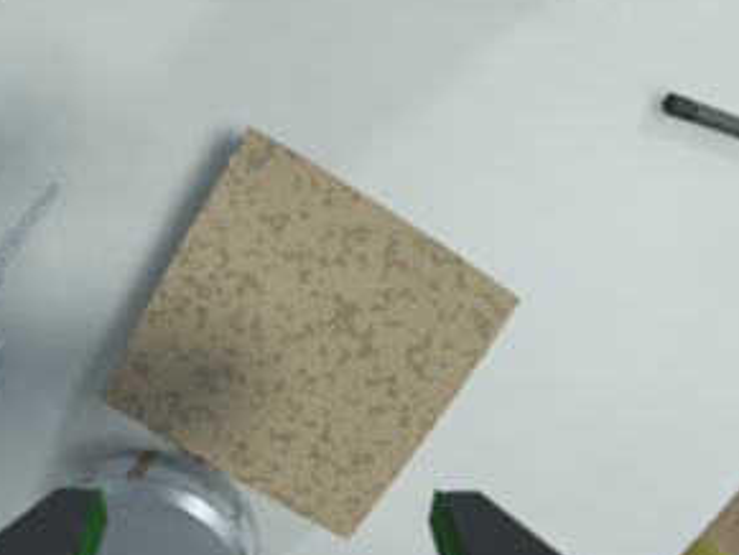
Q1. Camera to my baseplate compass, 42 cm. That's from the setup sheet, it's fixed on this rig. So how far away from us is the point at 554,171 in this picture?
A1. about 22 cm

